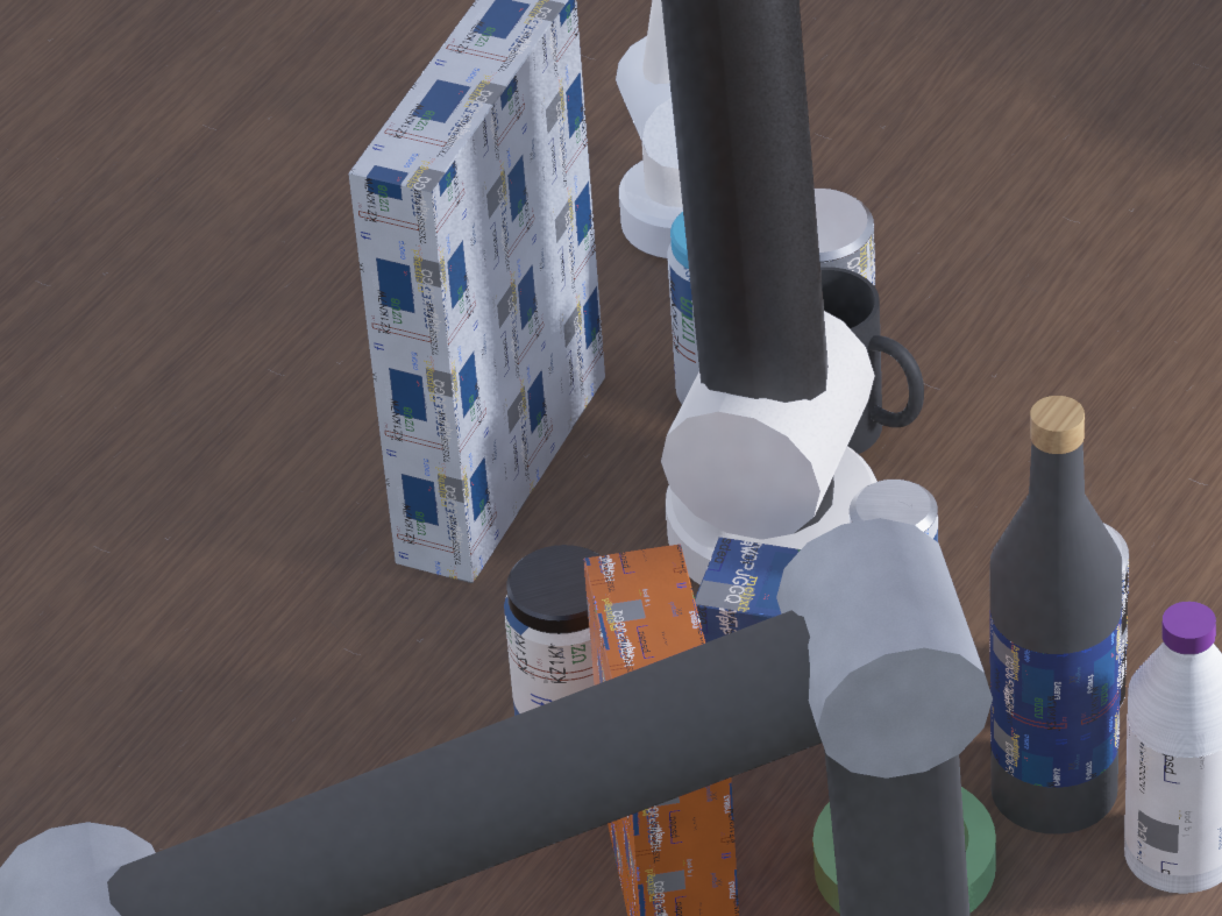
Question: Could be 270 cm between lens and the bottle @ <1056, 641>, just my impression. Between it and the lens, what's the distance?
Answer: 271 cm.

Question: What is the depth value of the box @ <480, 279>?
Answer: 289 cm.

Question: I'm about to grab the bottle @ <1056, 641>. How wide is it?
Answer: 7 cm.

